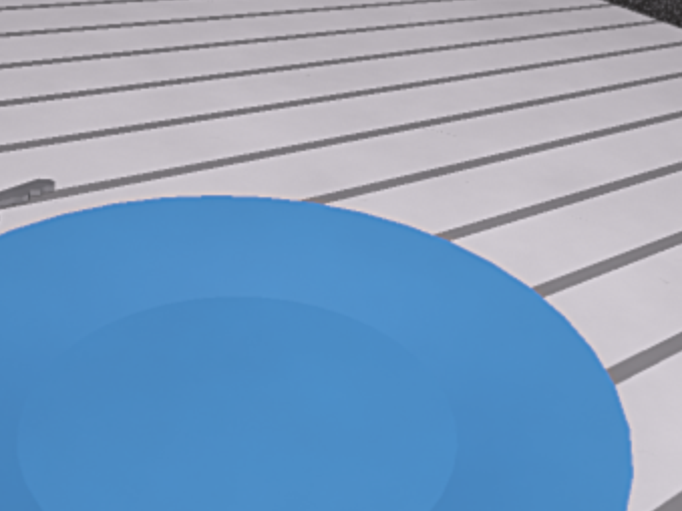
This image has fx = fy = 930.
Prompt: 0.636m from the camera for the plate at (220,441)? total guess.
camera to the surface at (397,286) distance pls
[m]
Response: 0.293

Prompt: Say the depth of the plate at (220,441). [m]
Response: 0.234

